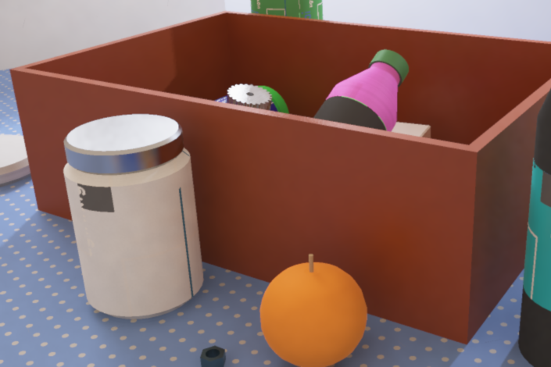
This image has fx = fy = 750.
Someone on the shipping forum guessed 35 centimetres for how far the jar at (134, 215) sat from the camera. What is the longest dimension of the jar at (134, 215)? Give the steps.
Distance from the camera ≈ 46.7 cm
Endpoints: (118, 115), (152, 316)
Apparent size = √((152 - 118)² + (316 - 115)²) = 204 px
Physical size = distance from the camera · apparent size / focal length = 46.7 · 204 / 750 = 12.7 cm
